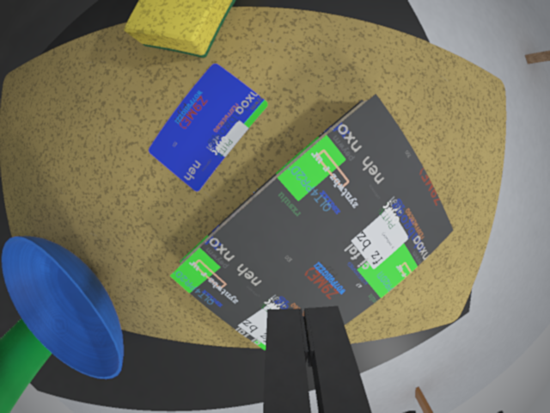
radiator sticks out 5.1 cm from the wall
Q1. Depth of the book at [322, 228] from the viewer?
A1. Around 16.1 cm.

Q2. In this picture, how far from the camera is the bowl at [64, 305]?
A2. 19.5 cm or so.

